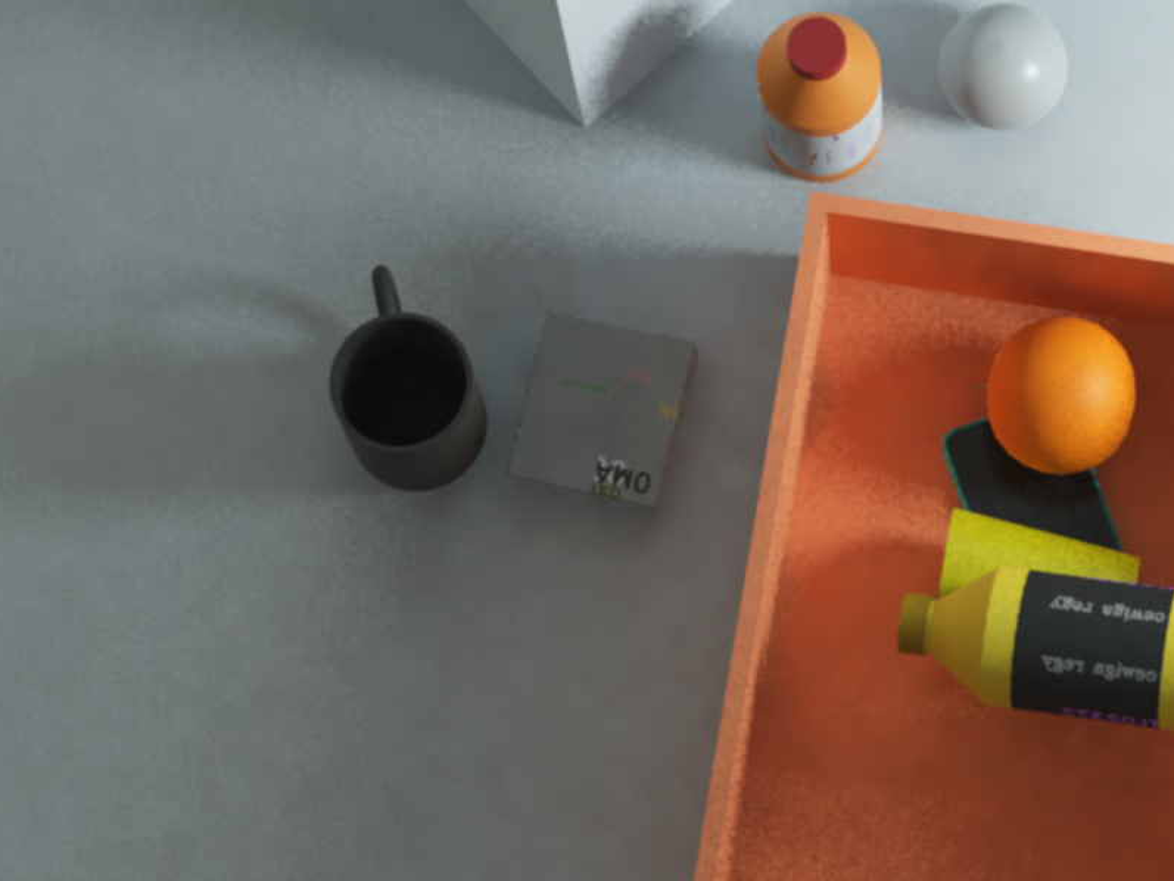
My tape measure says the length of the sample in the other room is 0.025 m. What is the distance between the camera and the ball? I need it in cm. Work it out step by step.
Actual span ≈ 6.5 cm
Endpoints: (940, 67), (1065, 67)
Span in the image = 1065 - 940 = 125 px
Focal length ≈ 4910 px
Distance = focal length * actual span / span in the image = 4910 * 6.5 / 125 = 255.3 cm
